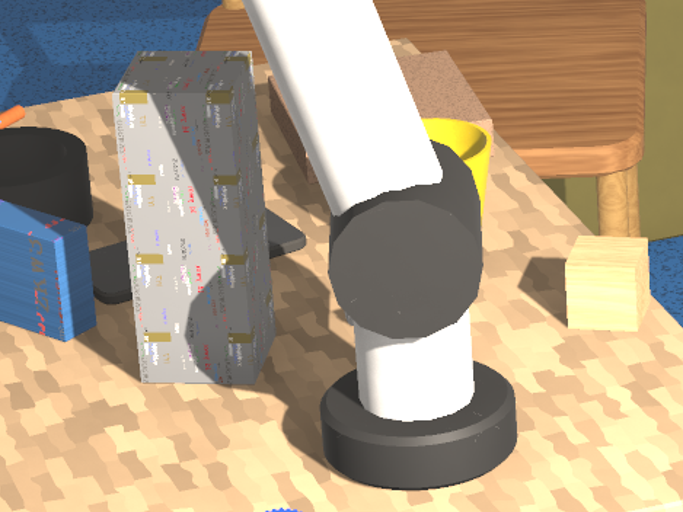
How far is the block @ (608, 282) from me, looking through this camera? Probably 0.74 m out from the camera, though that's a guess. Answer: 2.39 m
